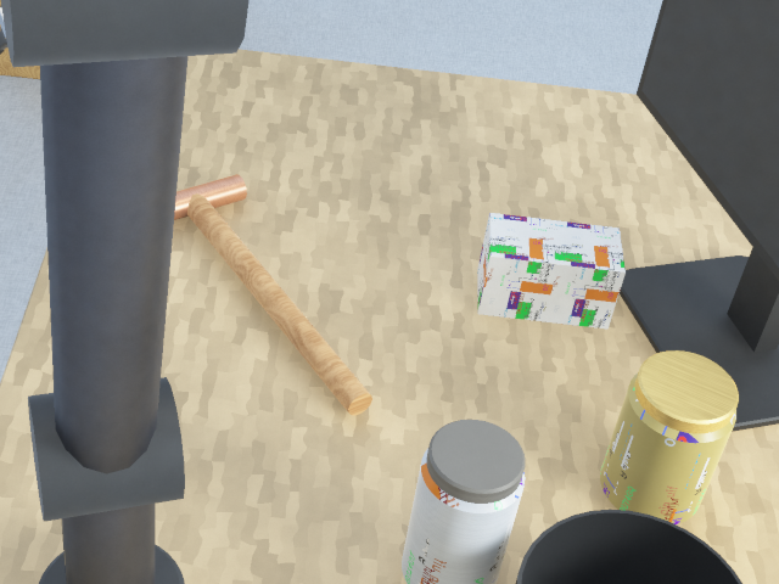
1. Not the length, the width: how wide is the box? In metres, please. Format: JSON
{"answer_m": 0.135}
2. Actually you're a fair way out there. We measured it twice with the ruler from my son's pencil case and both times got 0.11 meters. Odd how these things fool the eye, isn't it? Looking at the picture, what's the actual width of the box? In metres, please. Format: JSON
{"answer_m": 0.11}
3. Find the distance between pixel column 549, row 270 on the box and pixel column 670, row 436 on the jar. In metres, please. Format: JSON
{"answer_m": 0.206}
